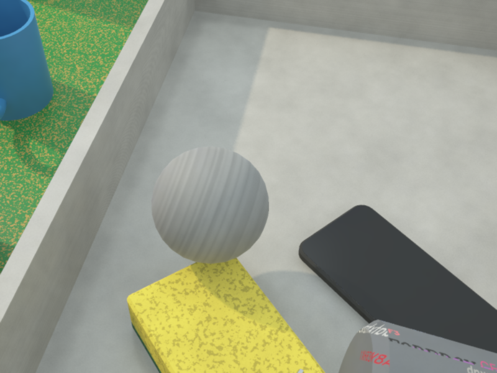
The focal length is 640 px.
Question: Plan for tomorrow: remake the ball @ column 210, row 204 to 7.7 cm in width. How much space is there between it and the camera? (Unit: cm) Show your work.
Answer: Real size ≈ 7.0 cm
Opposite edges: (151, 204), (268, 204)
Size in the image = 268 - 151 = 117 px
Distance from the camera = focal length * real size / size in the image = 640 * 7.0 / 117 = 38.3 cm
